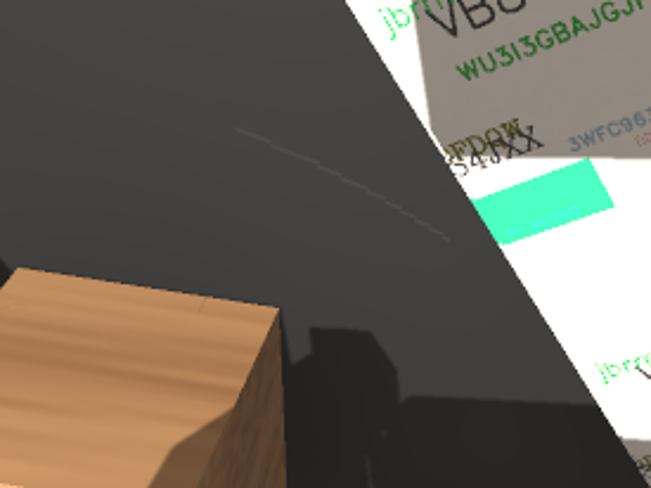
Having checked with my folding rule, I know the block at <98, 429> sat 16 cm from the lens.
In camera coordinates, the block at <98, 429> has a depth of 16 cm.
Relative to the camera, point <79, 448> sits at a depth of 15.7 cm.
